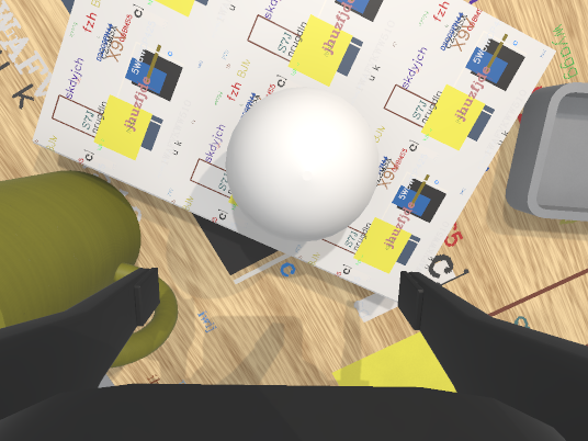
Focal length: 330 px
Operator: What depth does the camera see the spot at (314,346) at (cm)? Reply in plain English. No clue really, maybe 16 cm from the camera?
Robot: Maybe 20.2 cm.
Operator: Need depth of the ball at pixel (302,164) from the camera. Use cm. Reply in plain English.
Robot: Its depth is about 9.8 cm.
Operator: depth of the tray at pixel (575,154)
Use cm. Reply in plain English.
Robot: Depth: 17.5 cm.
